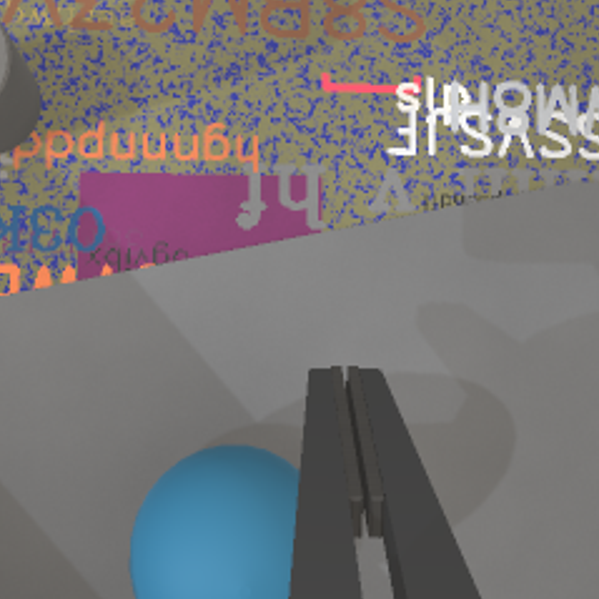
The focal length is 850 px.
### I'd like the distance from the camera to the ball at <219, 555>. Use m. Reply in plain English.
Estimated at 0.167 m.

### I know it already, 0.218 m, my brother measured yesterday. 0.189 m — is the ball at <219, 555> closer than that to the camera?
no

